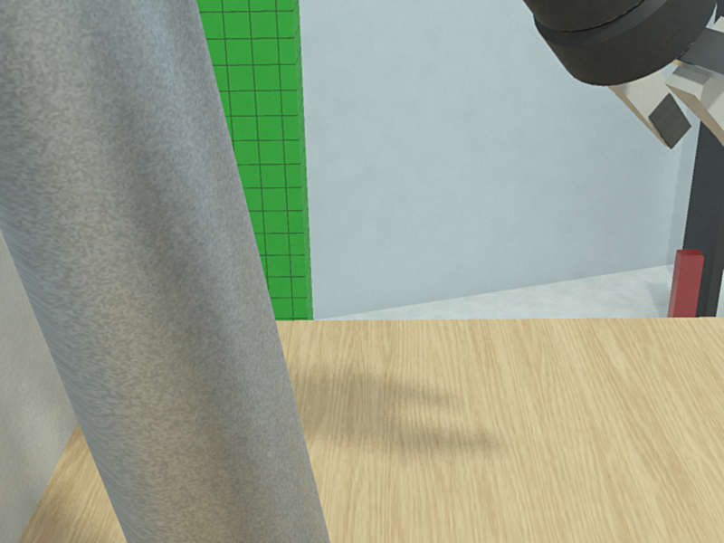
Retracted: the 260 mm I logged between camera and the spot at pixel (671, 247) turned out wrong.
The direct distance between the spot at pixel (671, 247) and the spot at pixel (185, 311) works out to 3136 mm.
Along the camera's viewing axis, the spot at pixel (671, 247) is 3236 mm out.
